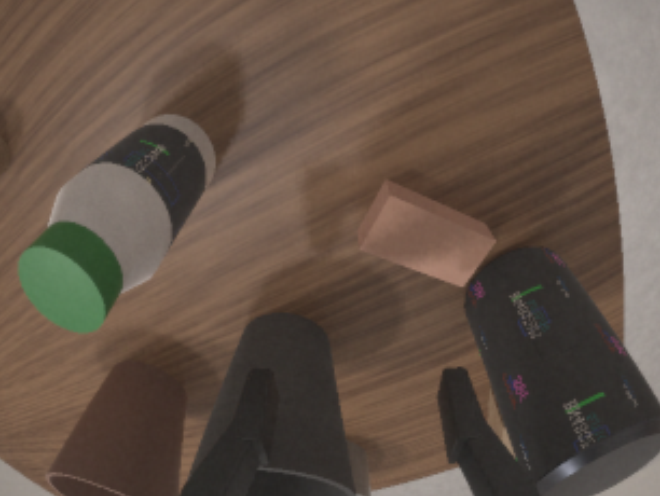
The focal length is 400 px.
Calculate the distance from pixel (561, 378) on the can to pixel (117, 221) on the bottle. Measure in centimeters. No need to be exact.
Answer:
16
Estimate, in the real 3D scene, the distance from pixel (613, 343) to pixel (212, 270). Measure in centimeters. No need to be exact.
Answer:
20
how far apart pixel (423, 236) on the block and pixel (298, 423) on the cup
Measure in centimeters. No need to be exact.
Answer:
10
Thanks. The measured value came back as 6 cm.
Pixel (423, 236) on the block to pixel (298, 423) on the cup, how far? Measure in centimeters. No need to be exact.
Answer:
6
